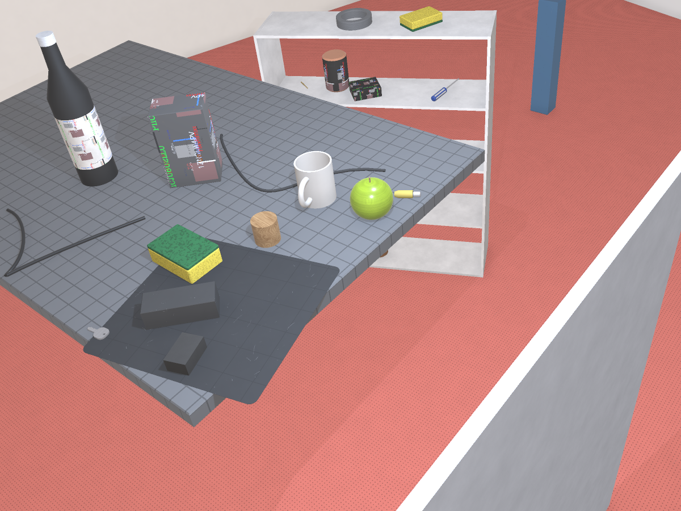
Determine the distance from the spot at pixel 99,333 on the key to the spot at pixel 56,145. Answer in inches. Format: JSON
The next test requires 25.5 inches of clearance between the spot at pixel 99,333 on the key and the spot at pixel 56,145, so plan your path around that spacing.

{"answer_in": 25.6}

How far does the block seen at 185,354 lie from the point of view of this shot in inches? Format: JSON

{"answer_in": 39.6}

